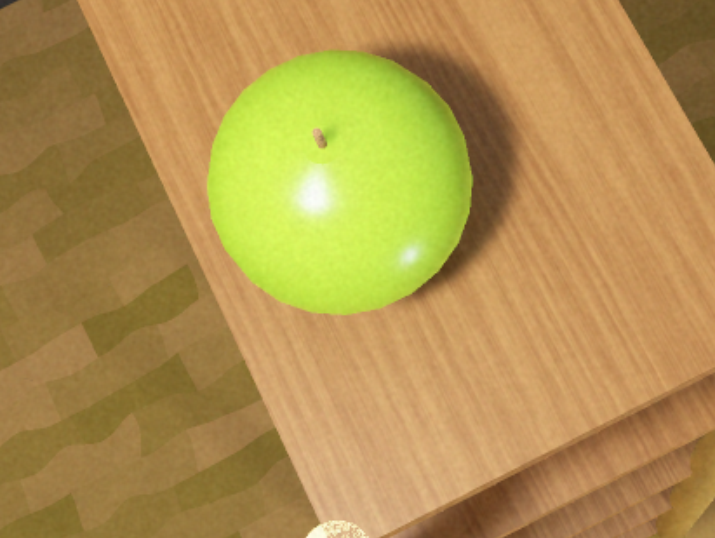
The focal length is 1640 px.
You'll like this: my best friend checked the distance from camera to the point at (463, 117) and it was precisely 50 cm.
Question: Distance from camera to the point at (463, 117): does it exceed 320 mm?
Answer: Yep

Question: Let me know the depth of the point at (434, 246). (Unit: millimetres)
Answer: Seen from the camera, the point at (434, 246) lies at a depth of 444 mm.

